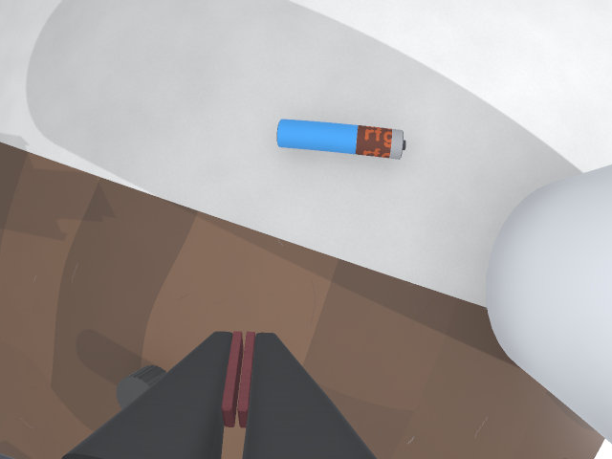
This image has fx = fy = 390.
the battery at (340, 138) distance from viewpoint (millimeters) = 129
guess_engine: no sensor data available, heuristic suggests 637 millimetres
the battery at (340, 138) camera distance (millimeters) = 129
